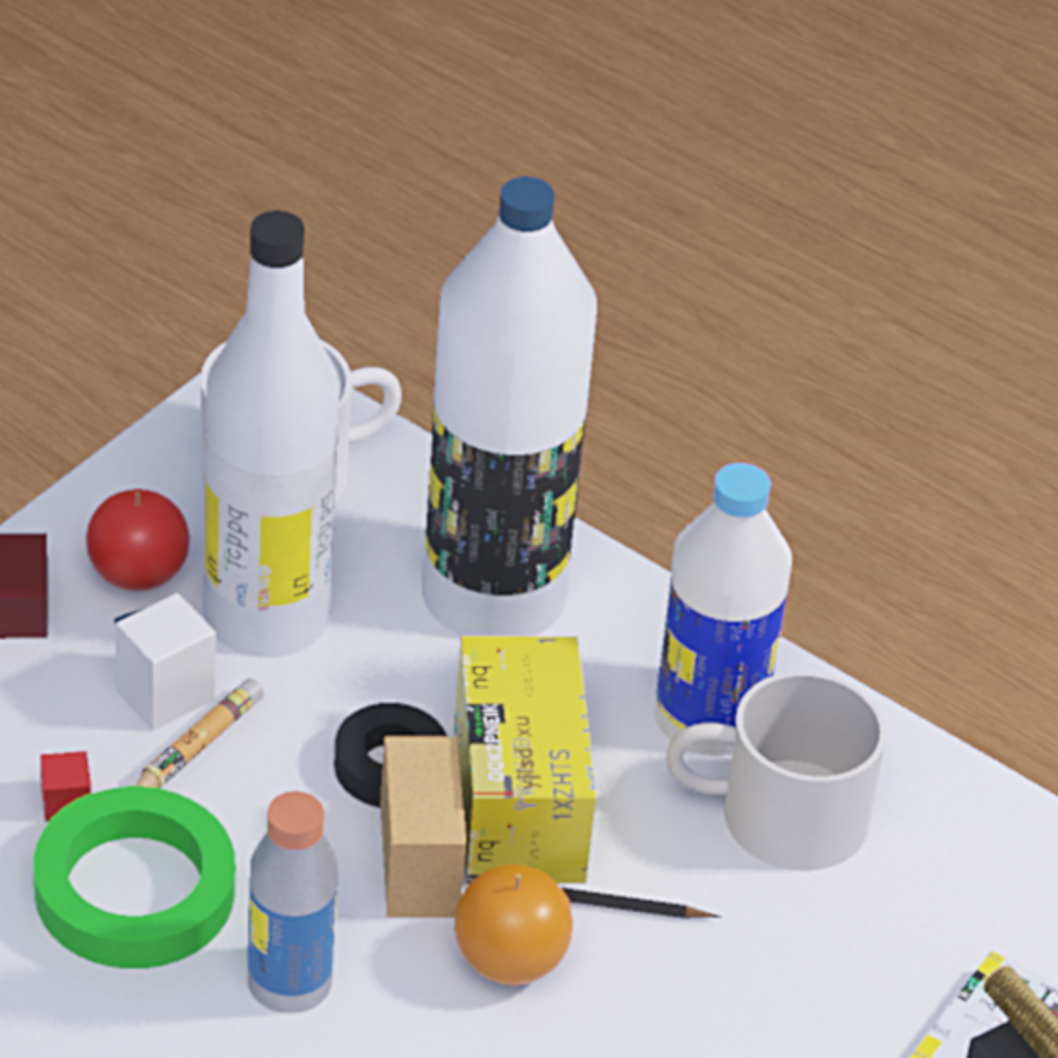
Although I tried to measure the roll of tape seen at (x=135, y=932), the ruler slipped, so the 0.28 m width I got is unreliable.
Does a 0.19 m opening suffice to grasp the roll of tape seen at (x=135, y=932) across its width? Yes
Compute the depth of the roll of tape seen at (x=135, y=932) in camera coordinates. About 2.09 m
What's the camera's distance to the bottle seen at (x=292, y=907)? About 2.02 m
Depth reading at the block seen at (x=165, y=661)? About 2.2 m
